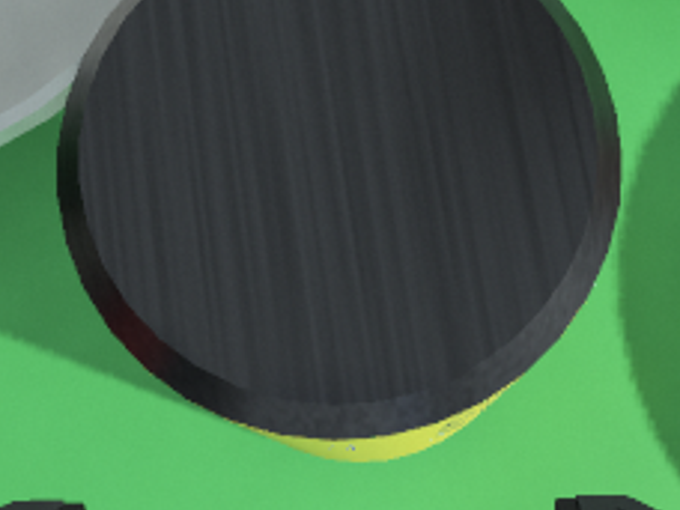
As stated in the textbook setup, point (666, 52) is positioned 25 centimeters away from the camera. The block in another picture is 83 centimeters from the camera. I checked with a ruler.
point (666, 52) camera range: 25 centimeters
